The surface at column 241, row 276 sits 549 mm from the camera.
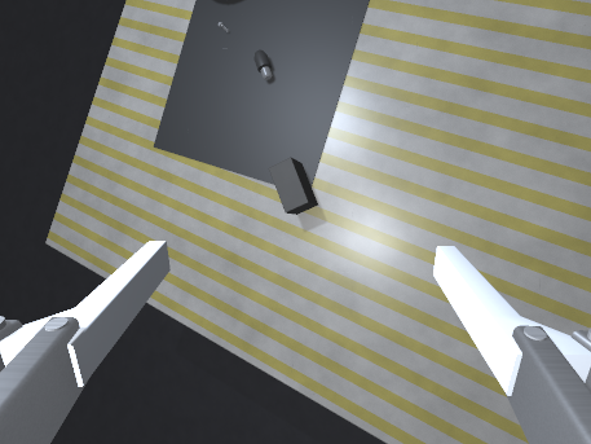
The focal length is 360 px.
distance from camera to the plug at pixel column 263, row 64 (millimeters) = 523
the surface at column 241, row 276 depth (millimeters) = 549
